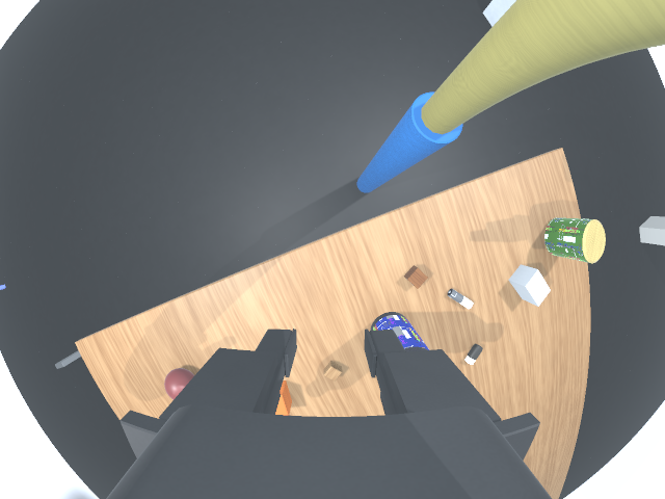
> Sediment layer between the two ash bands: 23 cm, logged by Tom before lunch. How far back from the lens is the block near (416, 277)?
Looks like 40.7 cm.
